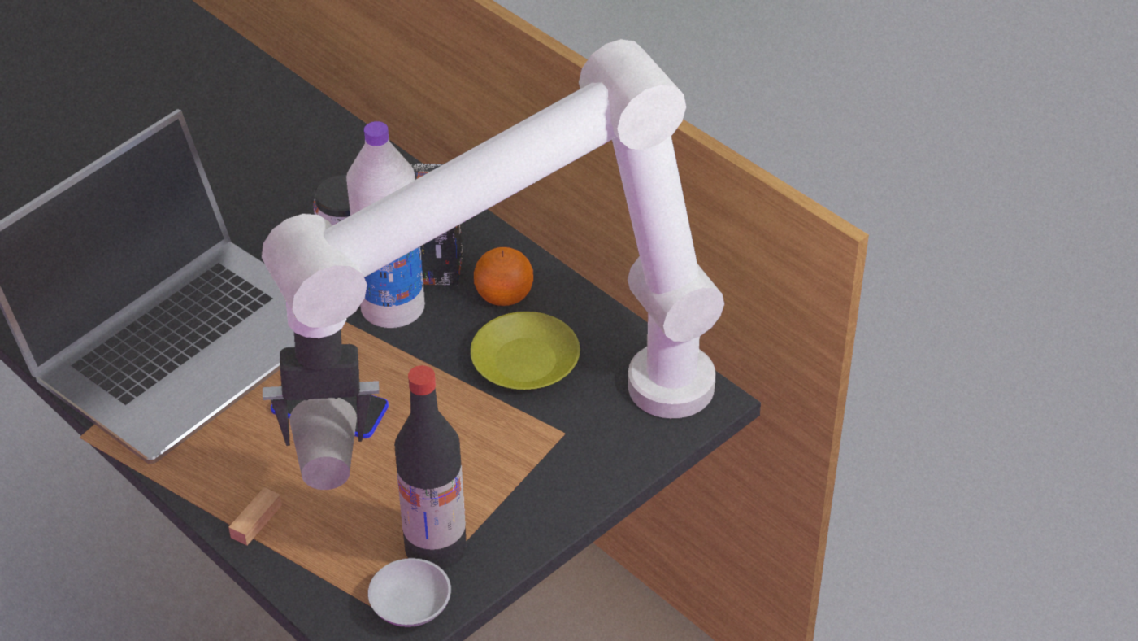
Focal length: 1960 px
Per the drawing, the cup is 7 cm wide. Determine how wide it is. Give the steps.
Actual size = 7.0 cm (given)
No estimate is needed, so the answer is 7.0 cm.
